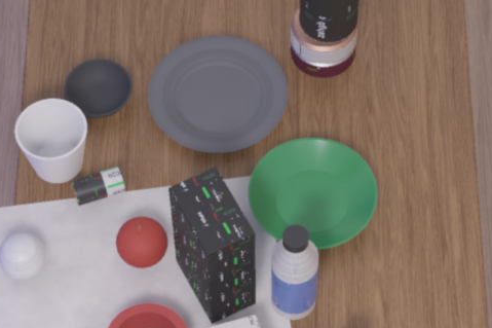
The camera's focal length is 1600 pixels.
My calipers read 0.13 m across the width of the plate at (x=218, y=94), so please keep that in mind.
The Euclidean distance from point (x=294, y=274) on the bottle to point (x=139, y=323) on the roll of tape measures 0.15 m.
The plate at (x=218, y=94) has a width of 0.13 m.
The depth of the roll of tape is 1.39 m.
